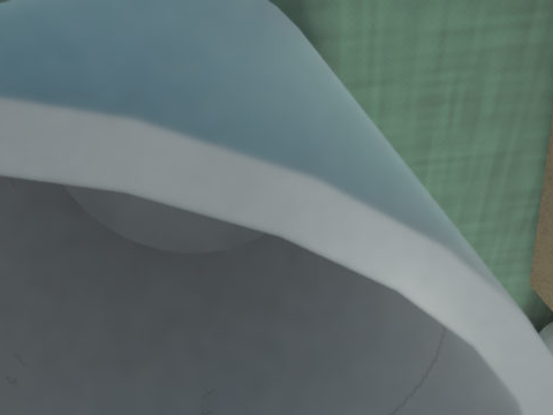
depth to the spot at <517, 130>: 12cm
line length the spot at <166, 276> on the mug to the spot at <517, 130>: 10.9cm
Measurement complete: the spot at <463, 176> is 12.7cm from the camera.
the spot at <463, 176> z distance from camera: 12.7cm
